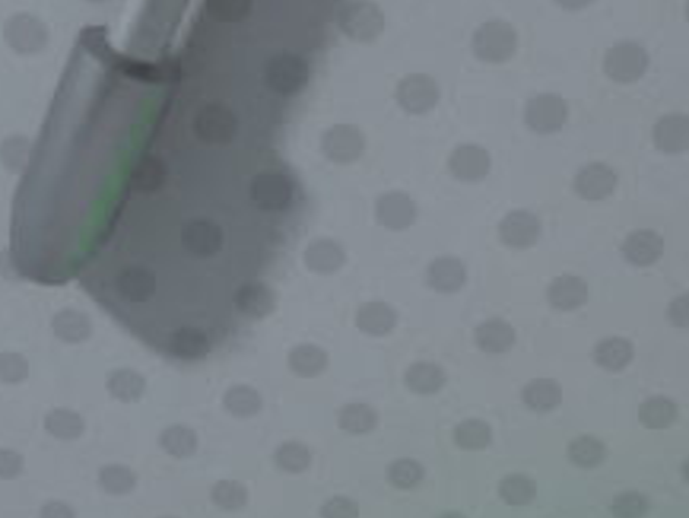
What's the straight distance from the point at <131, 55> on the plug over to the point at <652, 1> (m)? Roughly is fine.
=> 0.05 m
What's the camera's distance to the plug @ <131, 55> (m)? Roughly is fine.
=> 0.15 m
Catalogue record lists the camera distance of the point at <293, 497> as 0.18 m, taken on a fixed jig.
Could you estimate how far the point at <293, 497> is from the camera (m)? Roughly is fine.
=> 0.18 m
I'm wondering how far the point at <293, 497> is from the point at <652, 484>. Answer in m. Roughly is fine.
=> 0.04 m
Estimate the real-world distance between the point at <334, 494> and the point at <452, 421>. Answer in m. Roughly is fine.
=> 0.02 m
